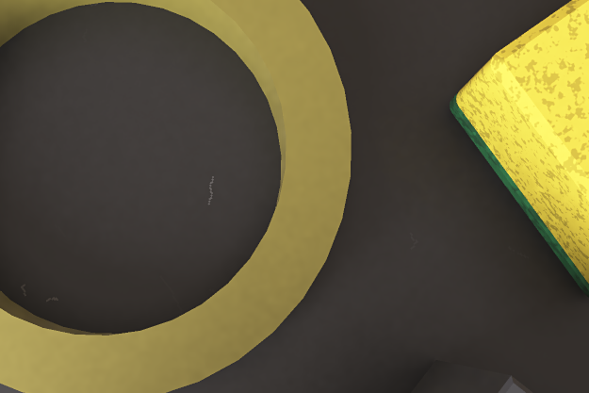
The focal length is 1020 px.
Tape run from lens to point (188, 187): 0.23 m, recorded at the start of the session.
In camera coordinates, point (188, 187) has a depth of 0.23 m.
